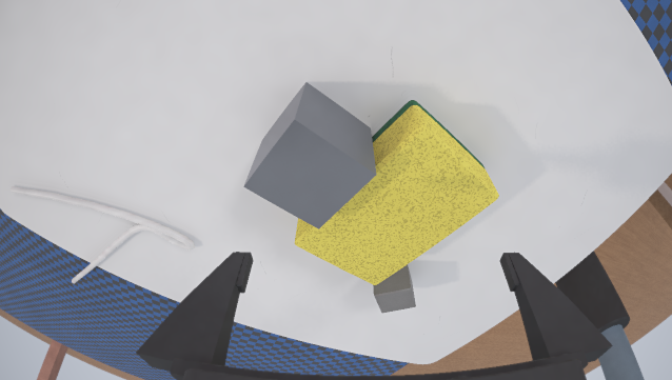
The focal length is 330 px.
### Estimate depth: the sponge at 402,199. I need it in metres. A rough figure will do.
0.18

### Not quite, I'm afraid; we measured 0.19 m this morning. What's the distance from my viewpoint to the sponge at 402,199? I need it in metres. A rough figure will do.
0.19

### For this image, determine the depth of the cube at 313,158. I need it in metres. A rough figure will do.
0.16

